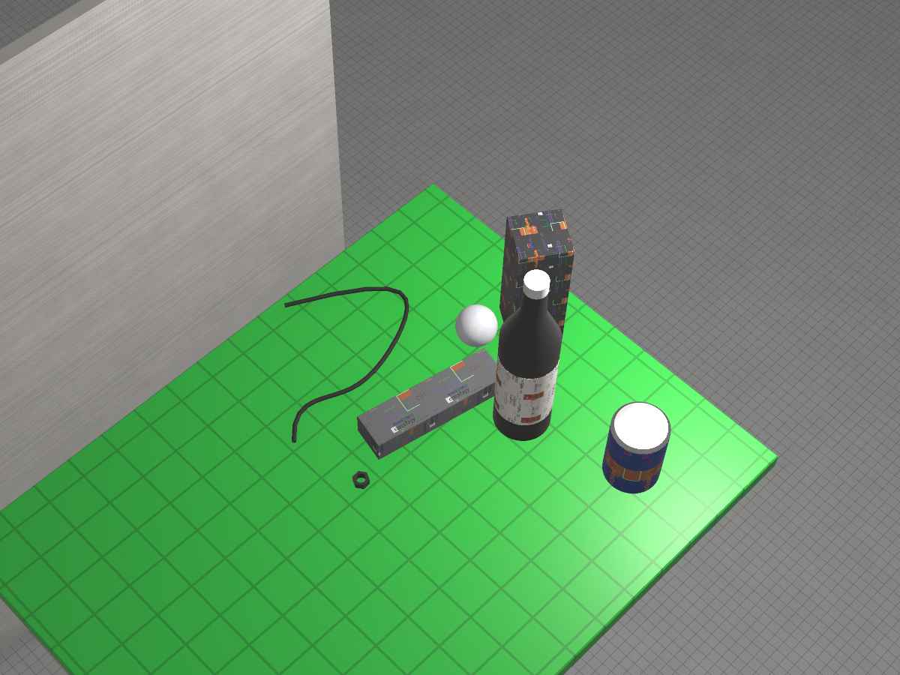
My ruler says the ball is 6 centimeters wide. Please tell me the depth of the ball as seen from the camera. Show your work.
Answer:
Real span = 6.0 cm (your figure)
Edge pixels: (461, 311), (491, 340)
Span in pixels = √((491 − 461)² + (340 − 311)²) = 42 px
Focal length ≈ 1530 px
Depth = focal length × real span / span in pixels = 1530 × 6.0 / 42 = 218.6 cm
